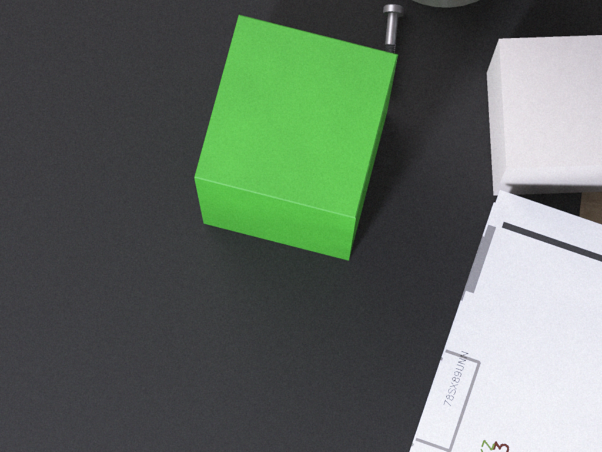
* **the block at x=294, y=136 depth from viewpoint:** 71 cm
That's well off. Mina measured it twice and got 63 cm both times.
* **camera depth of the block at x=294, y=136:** 63 cm
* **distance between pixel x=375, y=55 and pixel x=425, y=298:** 10 cm
